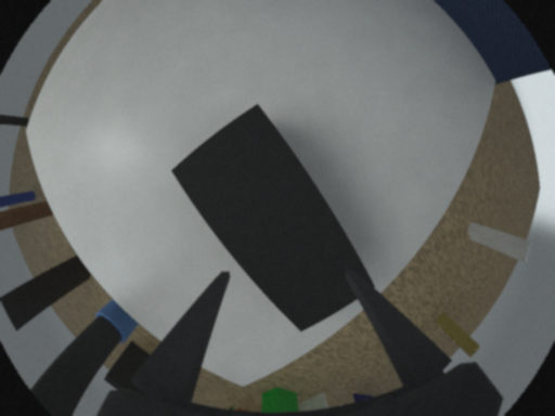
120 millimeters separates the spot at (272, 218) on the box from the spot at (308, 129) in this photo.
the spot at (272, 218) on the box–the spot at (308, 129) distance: 120 millimeters
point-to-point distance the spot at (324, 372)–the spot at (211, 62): 2444 millimeters
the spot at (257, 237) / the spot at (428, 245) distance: 1745 millimeters
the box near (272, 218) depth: 172 millimeters
